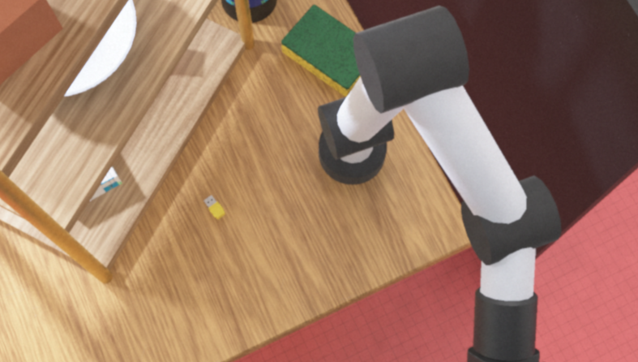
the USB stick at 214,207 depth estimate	1.023 m
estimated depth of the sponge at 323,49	1.071 m
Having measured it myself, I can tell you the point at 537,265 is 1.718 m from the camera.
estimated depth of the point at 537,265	1.718 m
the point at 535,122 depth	1.2 m
